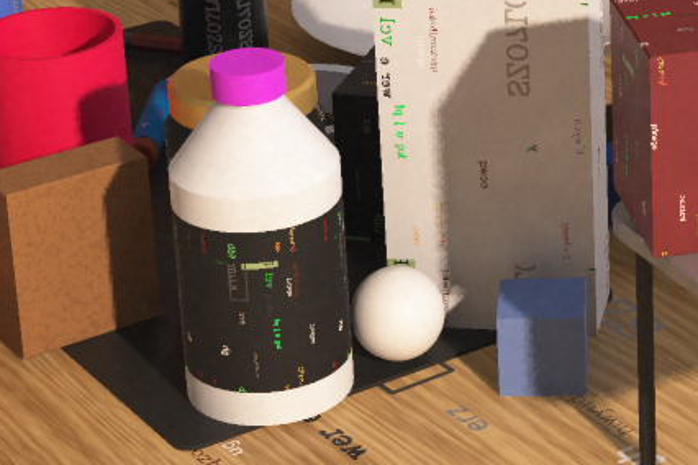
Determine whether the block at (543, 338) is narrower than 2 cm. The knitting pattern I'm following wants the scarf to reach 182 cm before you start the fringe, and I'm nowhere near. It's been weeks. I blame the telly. No
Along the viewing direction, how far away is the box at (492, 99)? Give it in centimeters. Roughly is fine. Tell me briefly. Roughly 109 cm.
